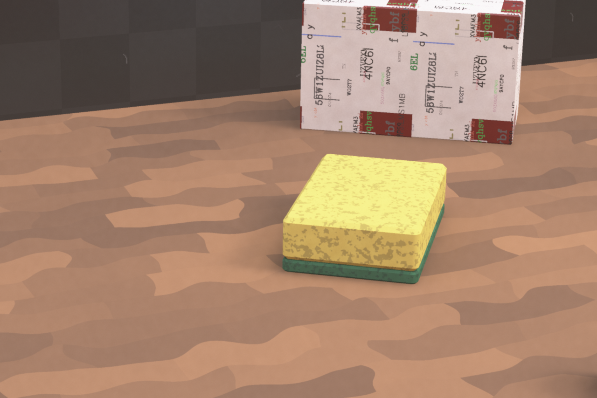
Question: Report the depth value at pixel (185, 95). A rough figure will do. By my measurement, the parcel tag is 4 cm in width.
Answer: Relative to the camera, pixel (185, 95) sits at a depth of 112 cm.

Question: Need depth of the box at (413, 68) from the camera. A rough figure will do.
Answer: The box at (413, 68) has a depth from the camera of 93 cm.

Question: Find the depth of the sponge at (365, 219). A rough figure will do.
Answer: Seen from the camera, the sponge at (365, 219) lies at a depth of 74 cm.

